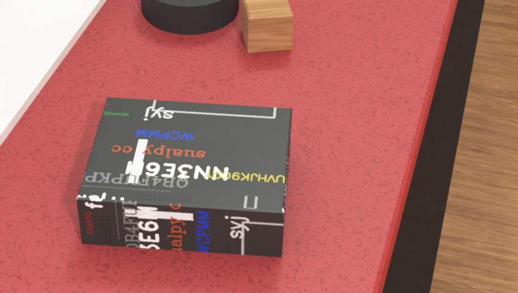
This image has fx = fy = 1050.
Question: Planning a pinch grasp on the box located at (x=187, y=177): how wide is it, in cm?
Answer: The true width of the box located at (x=187, y=177) is 8.9 cm.

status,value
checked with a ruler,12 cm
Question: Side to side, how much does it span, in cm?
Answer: For the box located at (x=187, y=177), the width is 12 cm.

